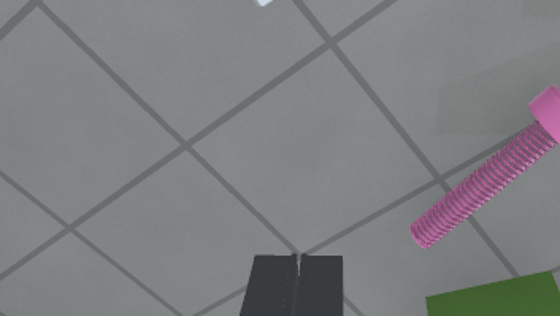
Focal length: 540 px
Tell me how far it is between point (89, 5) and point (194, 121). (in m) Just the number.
0.035
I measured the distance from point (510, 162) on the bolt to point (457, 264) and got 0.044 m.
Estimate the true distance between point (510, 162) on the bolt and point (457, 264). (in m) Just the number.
0.044
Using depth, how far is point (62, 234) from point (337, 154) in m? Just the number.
0.083
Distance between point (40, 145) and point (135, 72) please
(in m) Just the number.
0.035
